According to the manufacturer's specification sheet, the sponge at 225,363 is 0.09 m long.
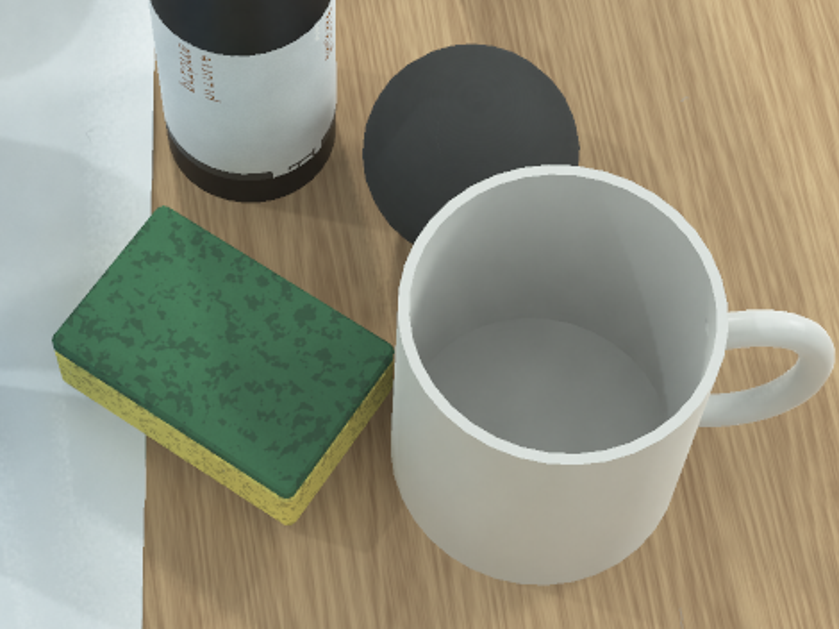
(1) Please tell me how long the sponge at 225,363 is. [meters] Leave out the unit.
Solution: 0.09
